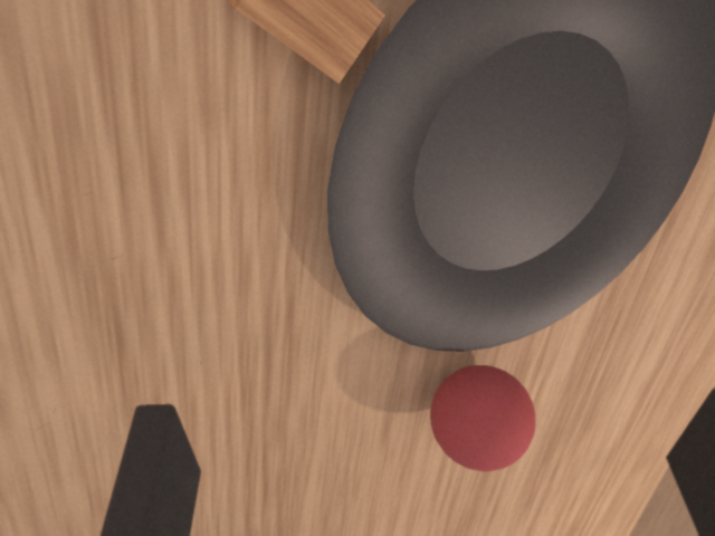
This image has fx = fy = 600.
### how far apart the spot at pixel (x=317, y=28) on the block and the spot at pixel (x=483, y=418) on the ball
around 20.4 centimetres

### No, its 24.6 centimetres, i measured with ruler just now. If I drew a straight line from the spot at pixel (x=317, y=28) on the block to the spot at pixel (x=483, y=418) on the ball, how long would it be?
24.6 centimetres

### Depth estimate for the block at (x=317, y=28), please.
around 23.1 centimetres

